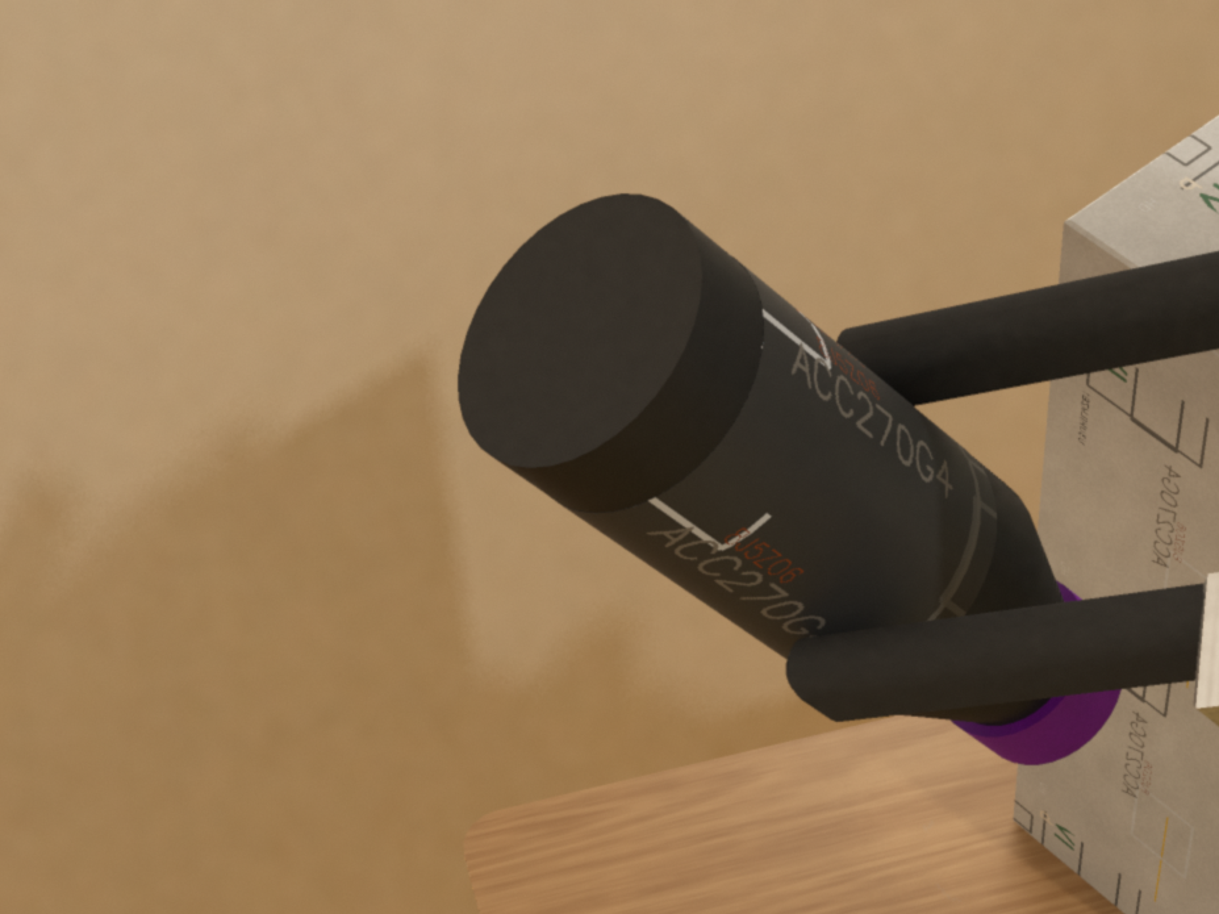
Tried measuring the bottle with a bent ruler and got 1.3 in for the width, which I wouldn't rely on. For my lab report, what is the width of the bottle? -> about 1.7 in
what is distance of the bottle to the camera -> about 16.9 in
